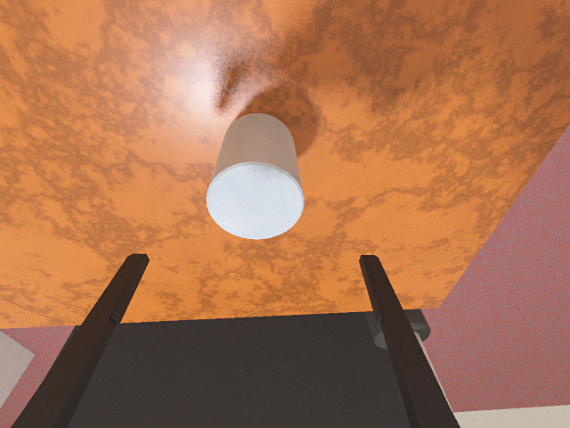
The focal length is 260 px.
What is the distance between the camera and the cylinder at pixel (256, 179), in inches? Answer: 5.7 inches.
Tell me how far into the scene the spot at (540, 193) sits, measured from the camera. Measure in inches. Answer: 46.4 inches.
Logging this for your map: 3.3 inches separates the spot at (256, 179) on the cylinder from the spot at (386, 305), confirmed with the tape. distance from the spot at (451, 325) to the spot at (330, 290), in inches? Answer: 79.2 inches.
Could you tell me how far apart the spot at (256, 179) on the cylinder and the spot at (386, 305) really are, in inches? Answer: 3.3 inches.
